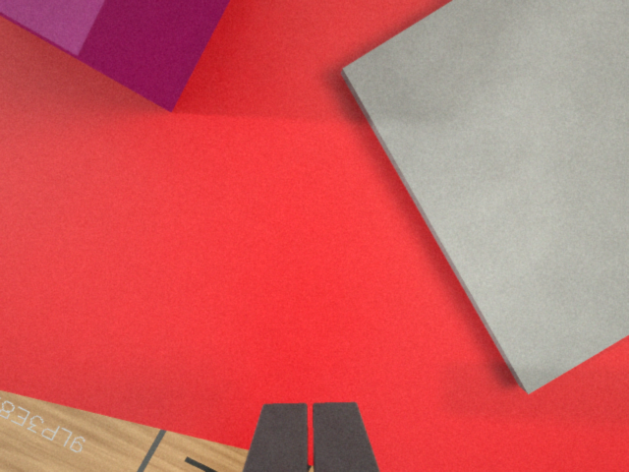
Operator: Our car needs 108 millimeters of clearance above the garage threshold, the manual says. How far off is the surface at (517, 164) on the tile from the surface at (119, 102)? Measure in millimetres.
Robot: 105 millimeters
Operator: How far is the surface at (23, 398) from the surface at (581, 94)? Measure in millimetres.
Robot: 172 millimeters
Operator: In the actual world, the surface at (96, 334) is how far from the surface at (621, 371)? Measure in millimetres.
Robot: 151 millimeters
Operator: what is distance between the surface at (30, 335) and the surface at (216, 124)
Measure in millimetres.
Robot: 77 millimeters
